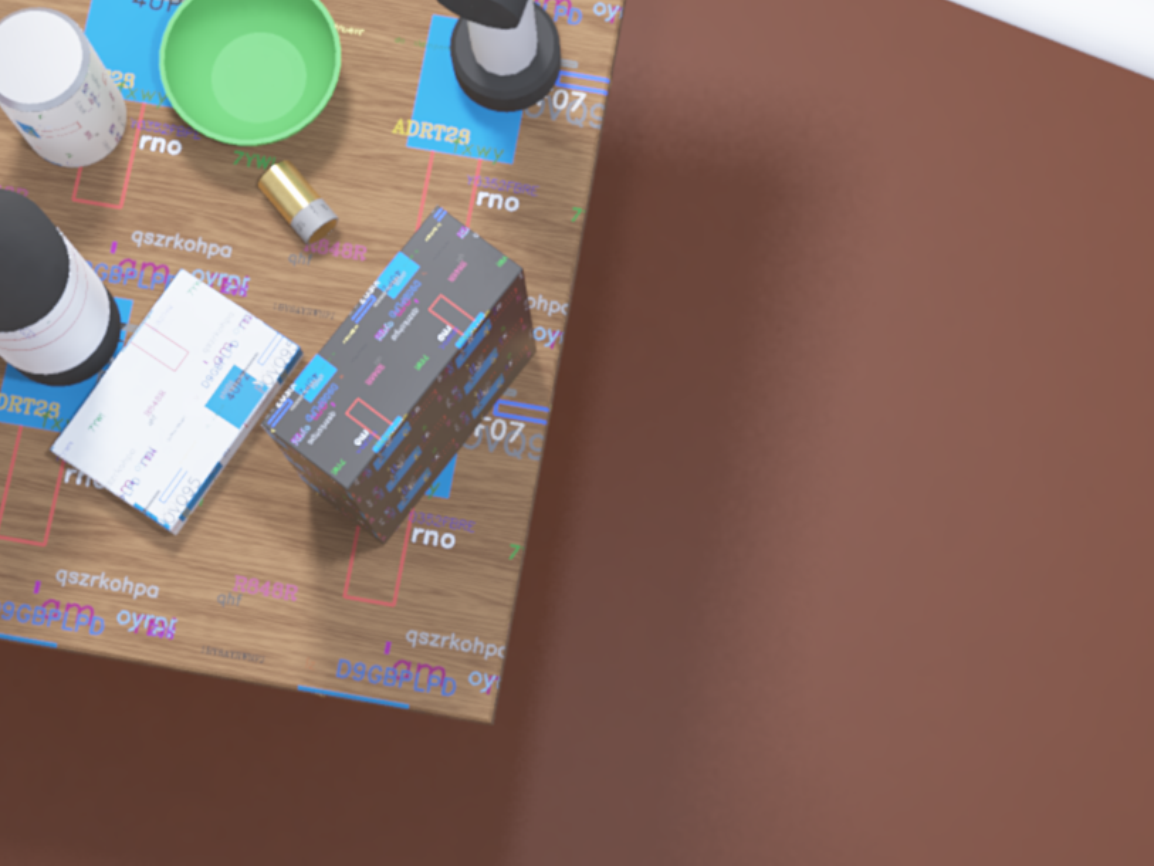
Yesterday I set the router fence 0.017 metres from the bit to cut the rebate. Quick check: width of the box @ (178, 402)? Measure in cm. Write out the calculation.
Depth ≈ 156.9 cm
Edge pixels: (118, 358), (238, 444)
Apparent size = √((238 − 118)² + (444 − 358)²) = 148 px
Focal length ≈ 2530 px
True size = depth × apparent size / focal length = 156.9 × 148 / 2530 = 9.2 cm
